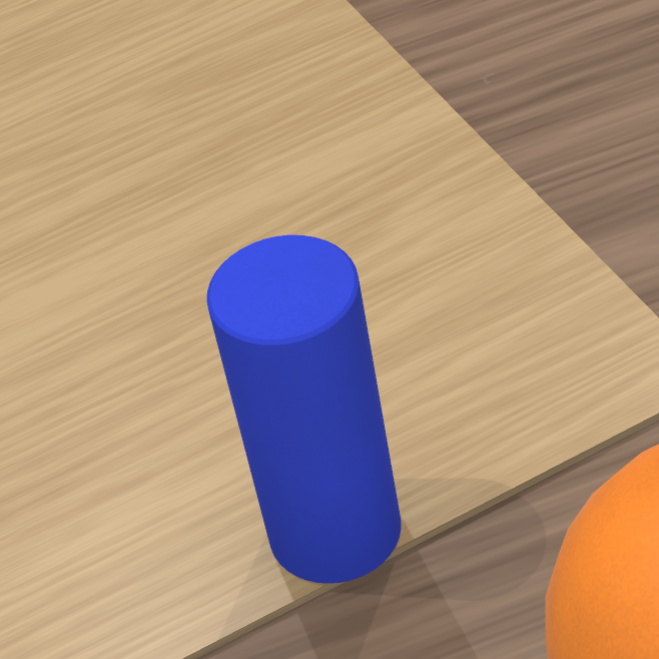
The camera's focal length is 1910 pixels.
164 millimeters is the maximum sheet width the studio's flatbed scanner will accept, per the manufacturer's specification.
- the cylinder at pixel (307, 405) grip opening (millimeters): 28
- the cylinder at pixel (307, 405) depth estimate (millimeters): 362
